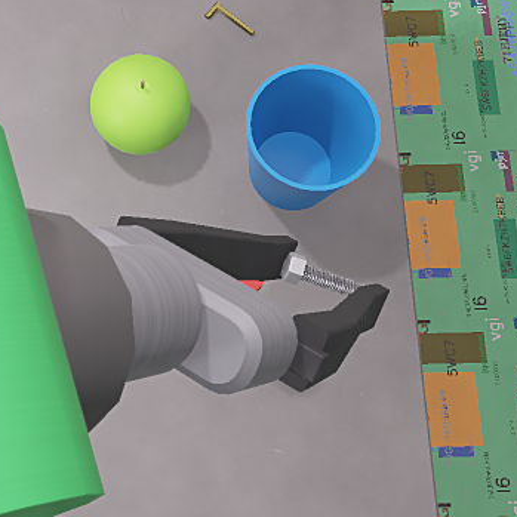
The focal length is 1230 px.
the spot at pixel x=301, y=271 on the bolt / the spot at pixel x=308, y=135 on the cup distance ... 33.3 cm
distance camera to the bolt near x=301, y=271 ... 55.8 cm
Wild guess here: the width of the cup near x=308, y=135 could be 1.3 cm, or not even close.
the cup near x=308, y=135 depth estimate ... 87.8 cm
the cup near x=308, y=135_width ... 9.1 cm
